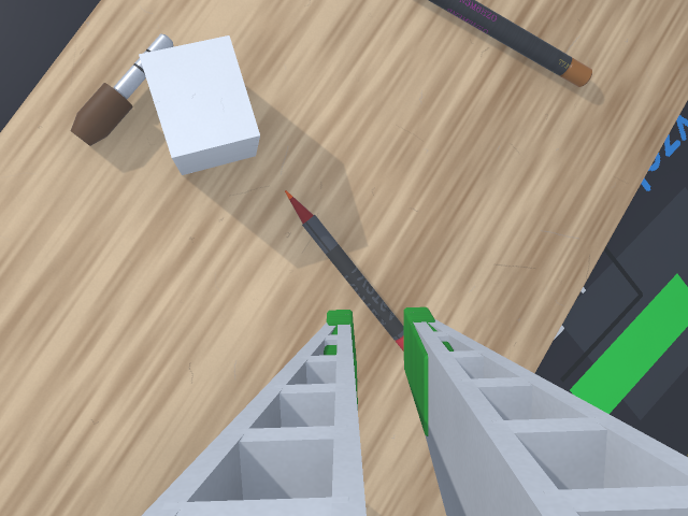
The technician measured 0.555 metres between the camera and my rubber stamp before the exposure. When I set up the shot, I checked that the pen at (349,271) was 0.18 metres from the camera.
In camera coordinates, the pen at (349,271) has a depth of 0.18 metres.
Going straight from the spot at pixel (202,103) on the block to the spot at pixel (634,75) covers 0.177 metres.
